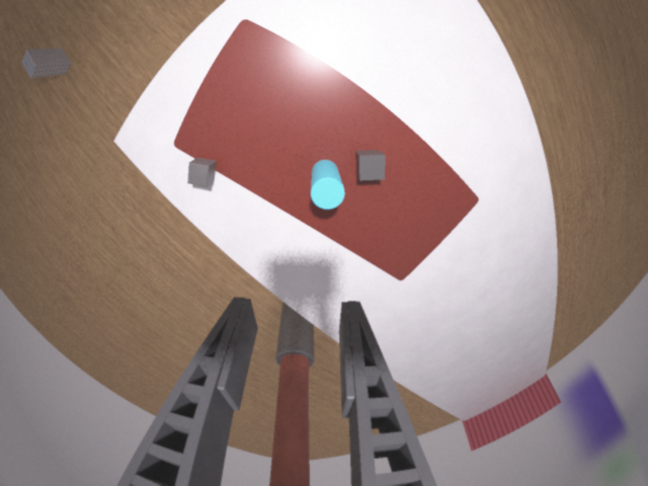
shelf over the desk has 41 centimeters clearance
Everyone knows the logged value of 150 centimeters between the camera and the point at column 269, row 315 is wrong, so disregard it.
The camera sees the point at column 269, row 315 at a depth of 138 centimeters.
